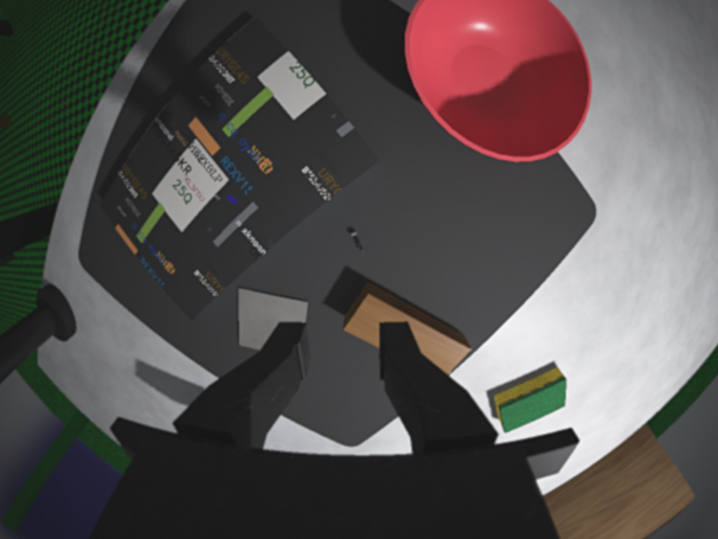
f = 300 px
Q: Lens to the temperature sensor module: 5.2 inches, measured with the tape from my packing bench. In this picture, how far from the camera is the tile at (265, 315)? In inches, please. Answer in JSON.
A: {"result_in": 11}
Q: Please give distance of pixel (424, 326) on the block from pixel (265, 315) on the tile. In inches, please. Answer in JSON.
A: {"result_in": 5.8}
